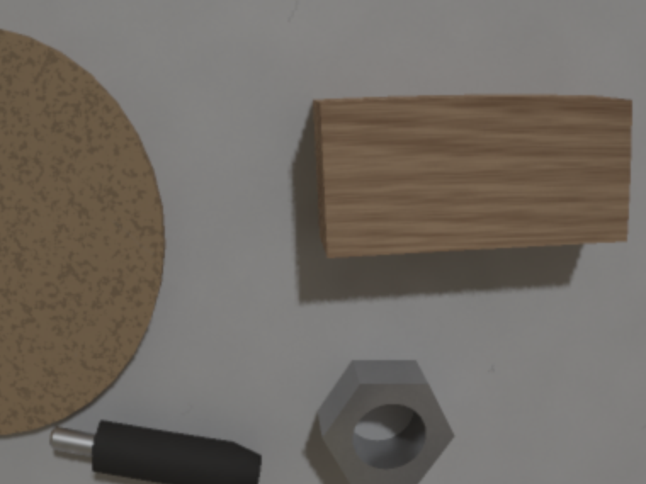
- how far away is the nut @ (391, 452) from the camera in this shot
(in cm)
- 16 cm.
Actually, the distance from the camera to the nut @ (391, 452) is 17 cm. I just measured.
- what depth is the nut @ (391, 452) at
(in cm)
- It's 17 cm.
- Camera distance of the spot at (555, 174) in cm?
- The depth is 15 cm.
